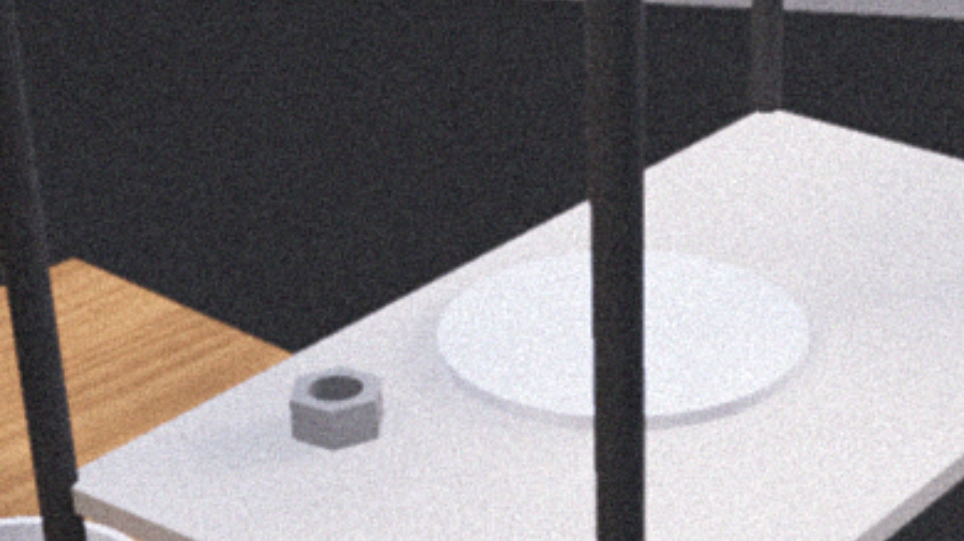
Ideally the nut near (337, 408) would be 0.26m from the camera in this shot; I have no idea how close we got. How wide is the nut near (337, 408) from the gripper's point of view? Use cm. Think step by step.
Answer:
Distance ≈ 55.1 cm
Endpoints: (290, 408), (381, 408)
Apparent span = 381 - 290 = 91 px
Focal length ≈ 2480 px
Physical span = distance × apparent span / focal length = 55.1 × 91 / 2480 = 2.0 cm
